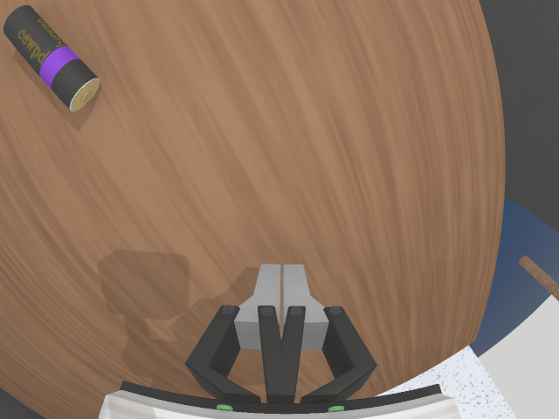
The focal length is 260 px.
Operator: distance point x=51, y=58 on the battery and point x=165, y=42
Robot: ~51 millimeters
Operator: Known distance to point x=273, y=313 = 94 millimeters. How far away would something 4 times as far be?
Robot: 376 millimeters
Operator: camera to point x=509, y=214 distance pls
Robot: ~1493 millimeters
